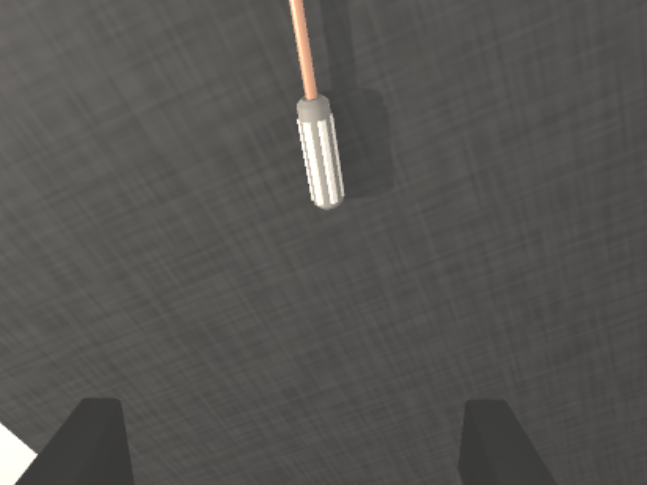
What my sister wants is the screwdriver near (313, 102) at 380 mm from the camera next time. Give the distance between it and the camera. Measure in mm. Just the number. 296
